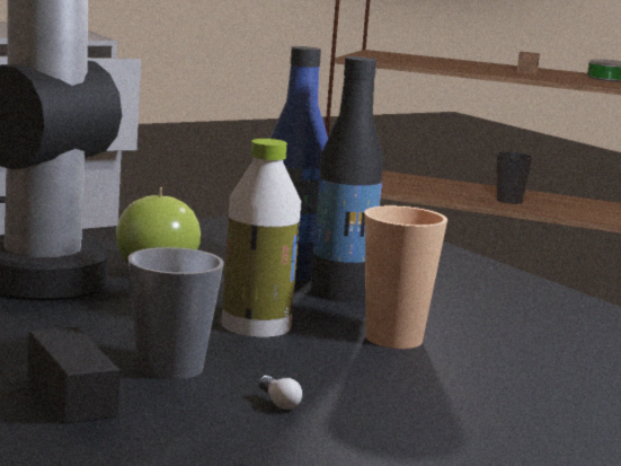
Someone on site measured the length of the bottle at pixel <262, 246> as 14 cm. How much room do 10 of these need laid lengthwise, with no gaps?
140 cm
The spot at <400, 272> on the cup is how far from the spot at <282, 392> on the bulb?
16 cm
